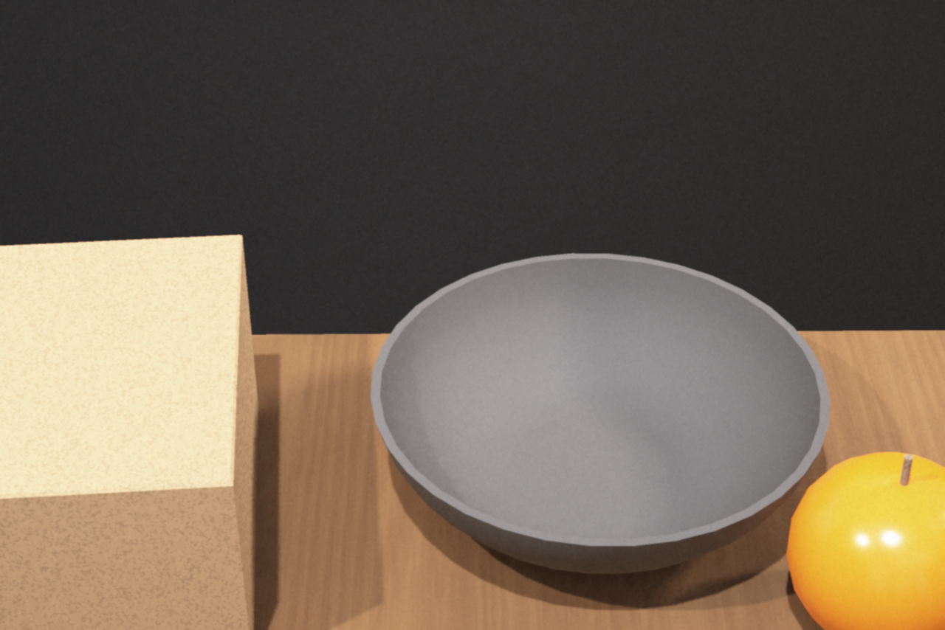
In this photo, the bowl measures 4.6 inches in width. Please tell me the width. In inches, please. 4.6
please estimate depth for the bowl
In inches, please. 20.3
